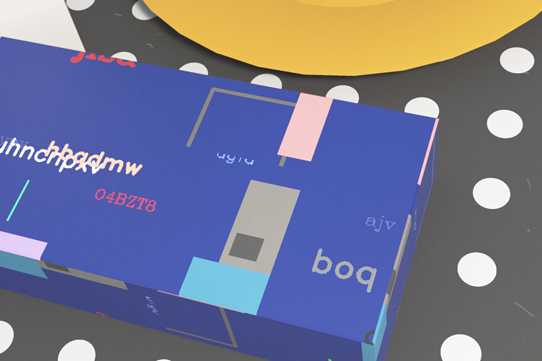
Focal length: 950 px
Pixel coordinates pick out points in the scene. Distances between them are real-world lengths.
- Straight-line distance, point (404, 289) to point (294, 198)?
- around 55 millimetres
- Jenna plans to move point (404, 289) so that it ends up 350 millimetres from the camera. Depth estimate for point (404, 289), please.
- around 339 millimetres
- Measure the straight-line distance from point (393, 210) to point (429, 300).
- around 43 millimetres
